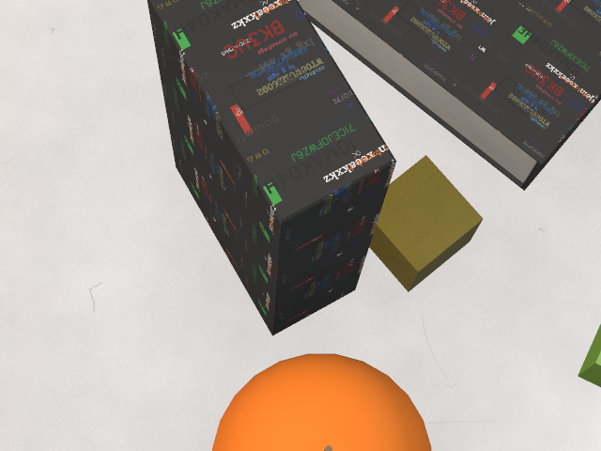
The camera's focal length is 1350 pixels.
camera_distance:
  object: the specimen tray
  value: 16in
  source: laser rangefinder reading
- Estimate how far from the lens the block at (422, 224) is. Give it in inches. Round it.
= 21
